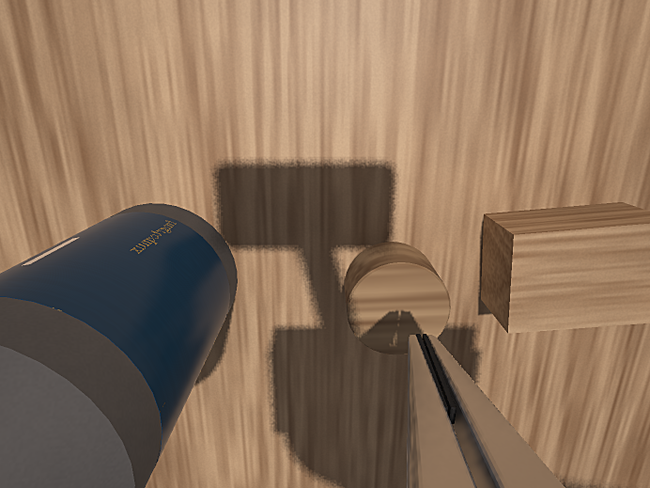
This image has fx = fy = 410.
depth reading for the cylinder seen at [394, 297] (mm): 155
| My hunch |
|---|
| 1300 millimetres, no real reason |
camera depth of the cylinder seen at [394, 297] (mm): 155
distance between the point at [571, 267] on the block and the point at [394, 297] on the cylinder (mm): 64
